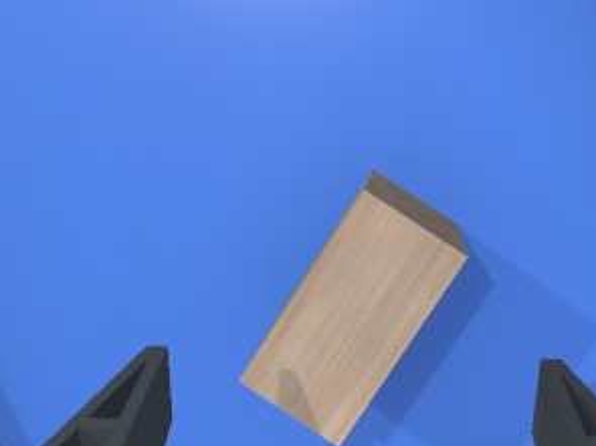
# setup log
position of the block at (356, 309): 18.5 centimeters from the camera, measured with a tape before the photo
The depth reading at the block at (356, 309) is 18.5 centimeters.
